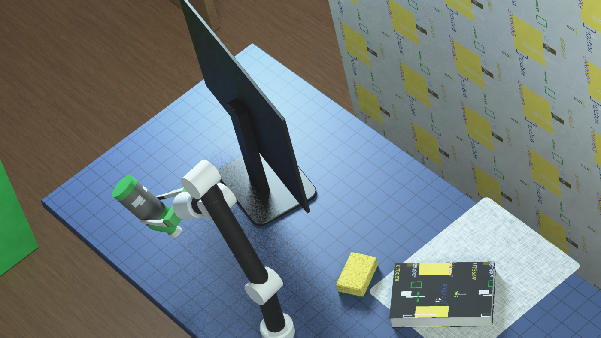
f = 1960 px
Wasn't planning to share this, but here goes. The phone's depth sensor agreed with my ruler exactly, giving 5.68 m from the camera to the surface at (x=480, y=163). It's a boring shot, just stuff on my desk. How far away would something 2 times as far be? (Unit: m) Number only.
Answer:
11.36
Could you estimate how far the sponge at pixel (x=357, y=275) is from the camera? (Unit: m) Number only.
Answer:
4.98
